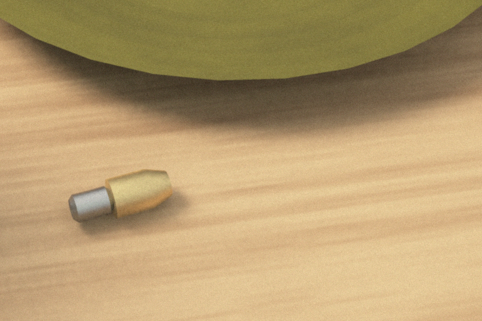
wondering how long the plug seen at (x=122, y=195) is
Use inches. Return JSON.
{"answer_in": 1.4}
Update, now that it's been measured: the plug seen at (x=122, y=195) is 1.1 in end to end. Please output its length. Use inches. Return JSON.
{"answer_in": 1.1}
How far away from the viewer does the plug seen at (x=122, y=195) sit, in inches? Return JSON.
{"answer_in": 9.5}
